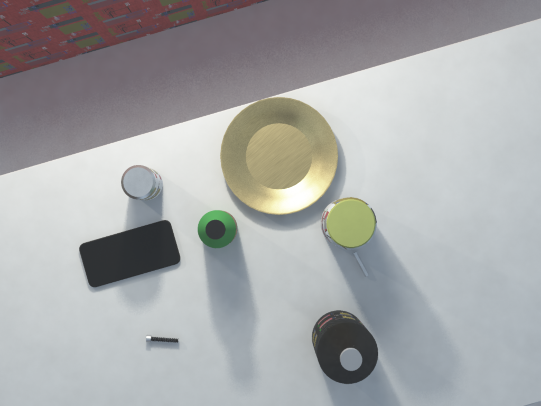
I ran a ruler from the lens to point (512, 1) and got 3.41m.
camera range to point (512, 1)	3.41m
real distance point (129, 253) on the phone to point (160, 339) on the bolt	0.18m
